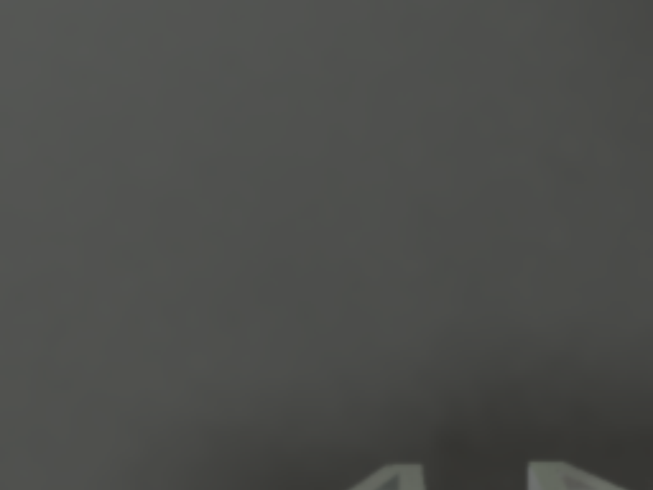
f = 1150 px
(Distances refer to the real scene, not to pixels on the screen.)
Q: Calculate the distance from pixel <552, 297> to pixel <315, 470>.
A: 3.6 centimetres
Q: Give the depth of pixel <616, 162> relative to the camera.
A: 12.1 centimetres
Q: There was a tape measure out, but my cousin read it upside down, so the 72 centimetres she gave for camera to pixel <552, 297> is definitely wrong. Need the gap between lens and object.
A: 12.9 centimetres
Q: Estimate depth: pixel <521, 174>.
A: 12.2 centimetres
